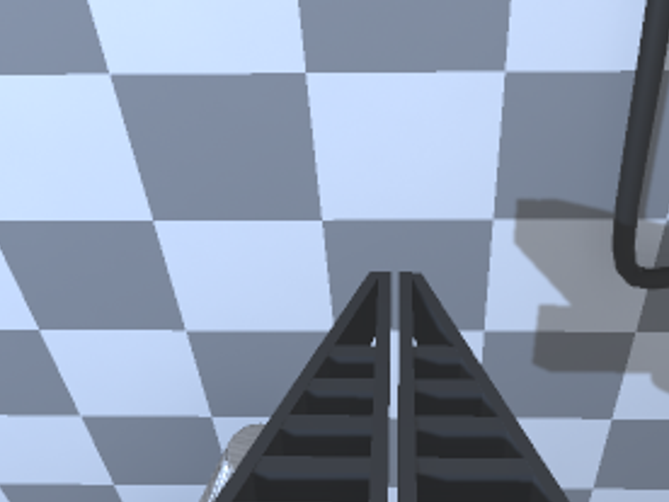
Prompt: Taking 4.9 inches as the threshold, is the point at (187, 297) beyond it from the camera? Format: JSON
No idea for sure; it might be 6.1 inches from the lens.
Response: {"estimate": true}

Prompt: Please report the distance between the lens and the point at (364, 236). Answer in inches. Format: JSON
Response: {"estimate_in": 7}

